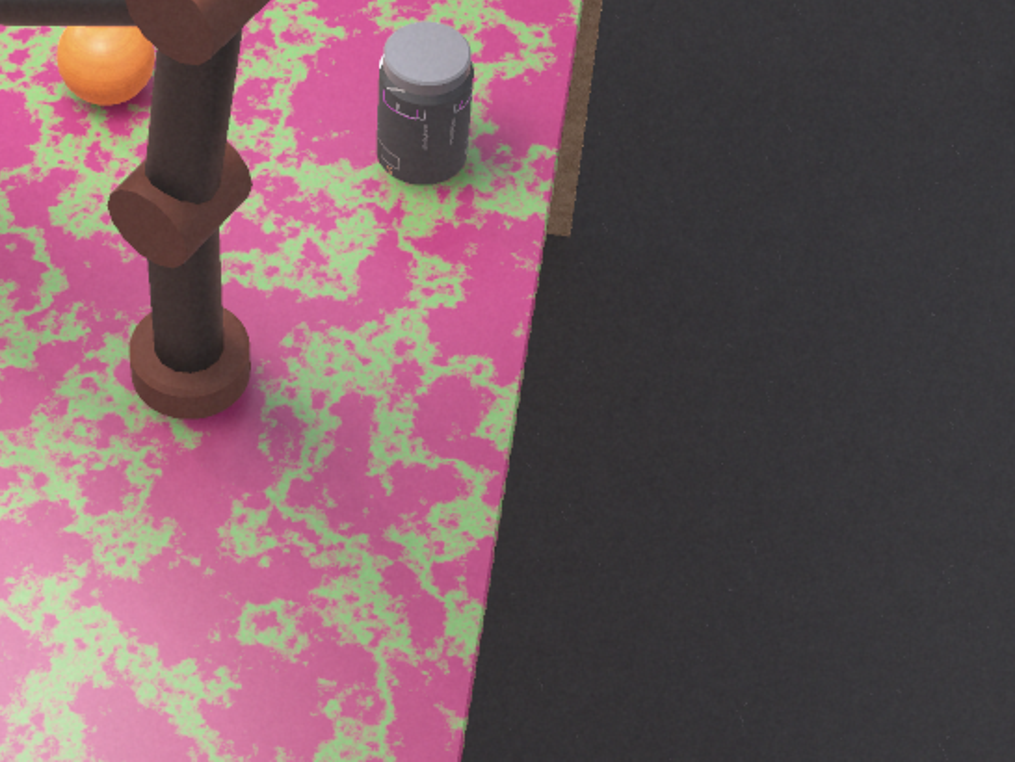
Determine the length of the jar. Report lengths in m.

0.13m

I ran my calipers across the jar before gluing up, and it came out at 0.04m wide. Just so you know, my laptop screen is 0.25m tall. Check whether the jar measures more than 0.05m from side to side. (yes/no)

no

